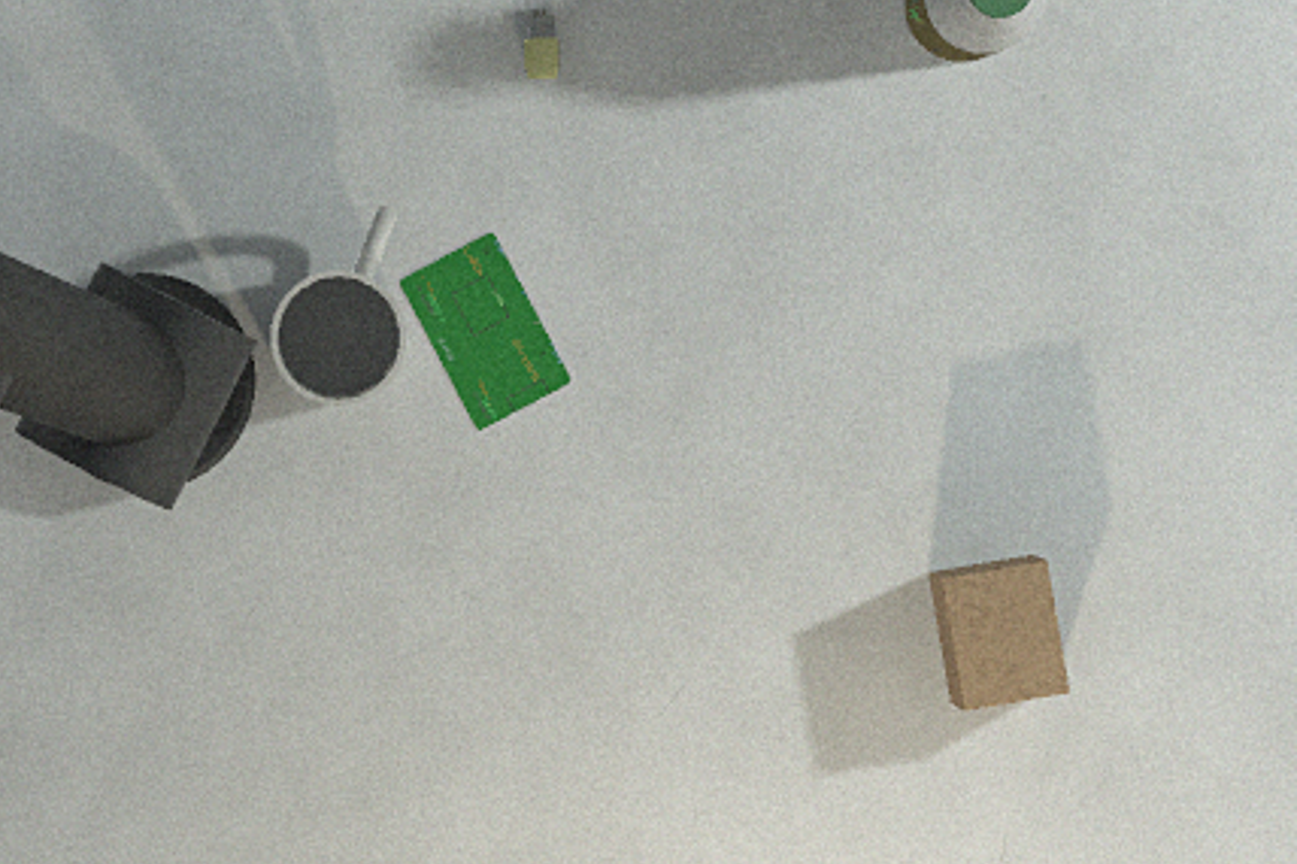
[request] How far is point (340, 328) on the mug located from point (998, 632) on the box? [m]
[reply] 0.36
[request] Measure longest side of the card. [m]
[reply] 0.08
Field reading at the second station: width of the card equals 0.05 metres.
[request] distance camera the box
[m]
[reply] 2.59
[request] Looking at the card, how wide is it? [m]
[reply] 0.05
